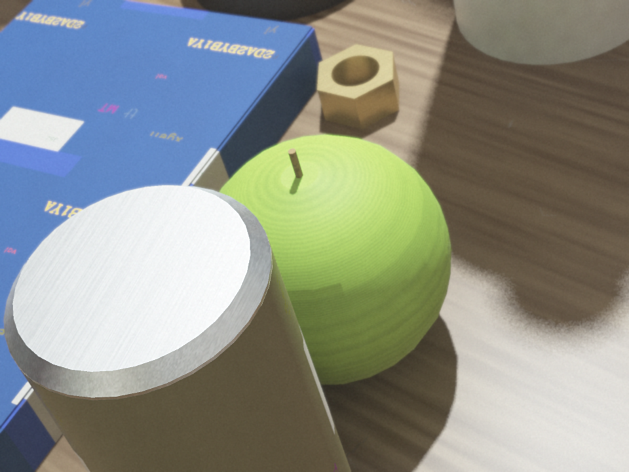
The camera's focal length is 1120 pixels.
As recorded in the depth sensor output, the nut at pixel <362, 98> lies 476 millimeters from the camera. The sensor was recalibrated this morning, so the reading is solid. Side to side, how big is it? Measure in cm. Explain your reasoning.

Depth: about 47.6 cm, as given
Endpoints: (319, 95), (397, 78)
Size in pixels = sqrt((397 - 319)^2 + (95 - 78)^2) = 80 px
Actual size = depth * size in pixels / focal length = 47.6 * 80 / 1120 = 3.4 cm
